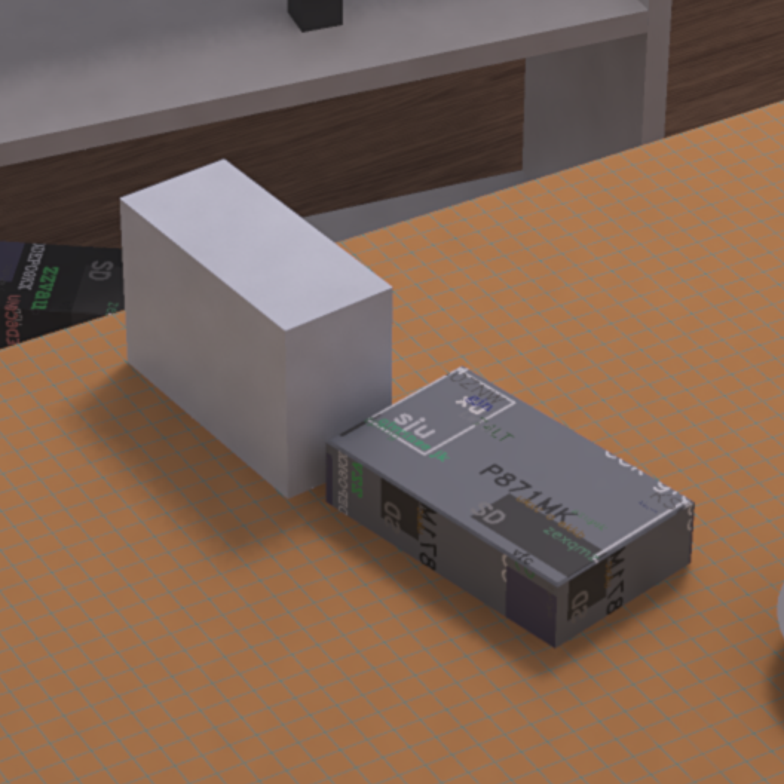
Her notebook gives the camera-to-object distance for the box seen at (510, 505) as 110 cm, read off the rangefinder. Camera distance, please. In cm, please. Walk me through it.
Depth ≈ 110.0 cm (from the question)
Answer: 110.0 cm
